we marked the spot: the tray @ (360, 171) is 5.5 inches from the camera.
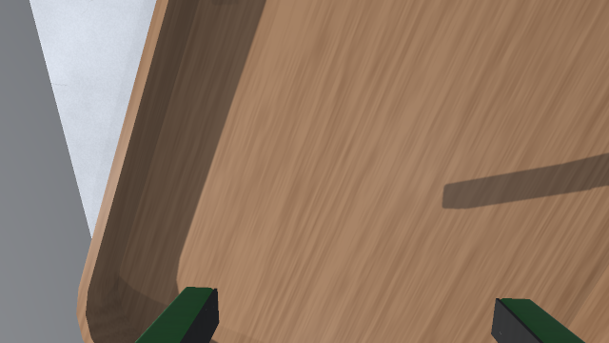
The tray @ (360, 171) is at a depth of 5.5 inches.
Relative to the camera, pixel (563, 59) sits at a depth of 5 inches.
